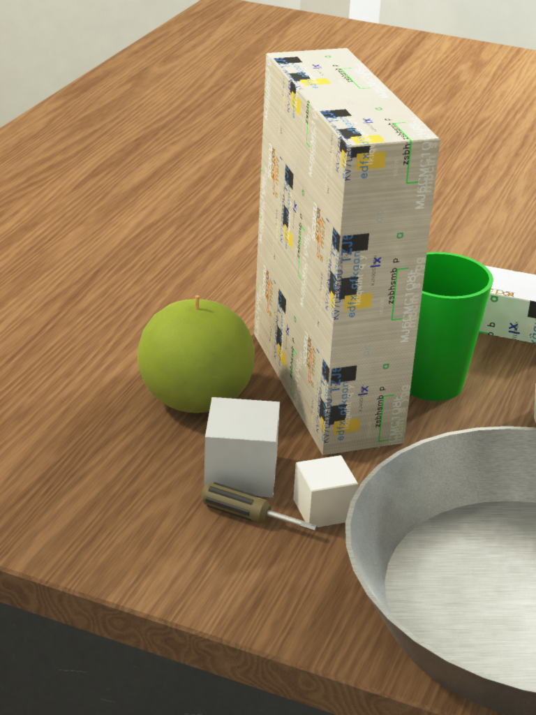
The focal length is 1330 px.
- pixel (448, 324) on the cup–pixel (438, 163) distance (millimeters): 447
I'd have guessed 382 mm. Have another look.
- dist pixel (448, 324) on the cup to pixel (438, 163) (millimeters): 447
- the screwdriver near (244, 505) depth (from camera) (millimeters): 847
